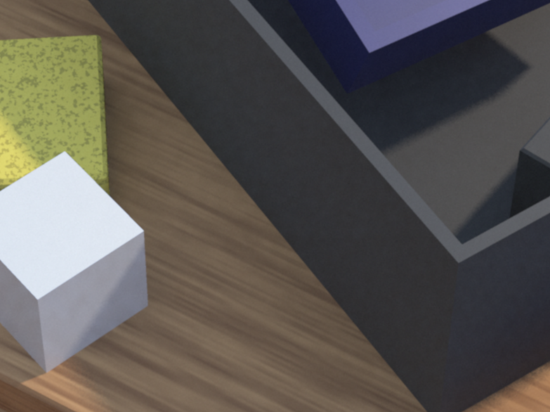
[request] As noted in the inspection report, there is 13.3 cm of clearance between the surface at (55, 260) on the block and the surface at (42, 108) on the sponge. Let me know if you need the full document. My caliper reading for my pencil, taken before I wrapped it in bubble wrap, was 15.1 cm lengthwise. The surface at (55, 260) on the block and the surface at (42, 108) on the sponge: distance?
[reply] 13.3 cm
